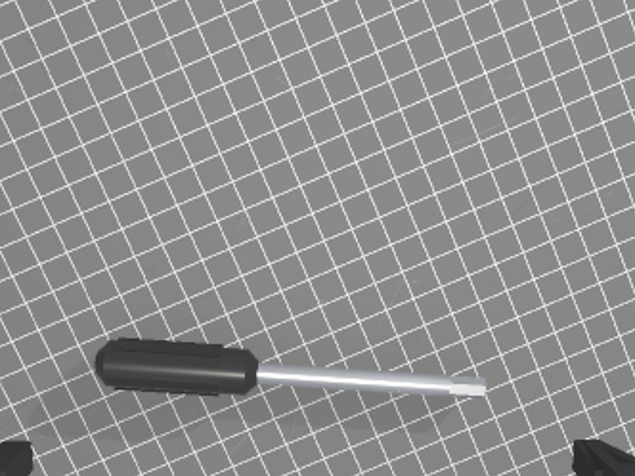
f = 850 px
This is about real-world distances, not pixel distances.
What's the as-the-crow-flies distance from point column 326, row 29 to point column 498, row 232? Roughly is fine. 3 inches
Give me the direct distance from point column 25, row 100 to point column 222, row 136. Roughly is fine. 2 inches
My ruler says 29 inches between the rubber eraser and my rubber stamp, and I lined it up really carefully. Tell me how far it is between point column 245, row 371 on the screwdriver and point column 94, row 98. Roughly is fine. 3 inches
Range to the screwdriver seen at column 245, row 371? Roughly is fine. 9 inches
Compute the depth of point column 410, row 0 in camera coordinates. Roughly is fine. 9 inches
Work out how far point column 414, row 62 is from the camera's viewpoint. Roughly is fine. 9 inches
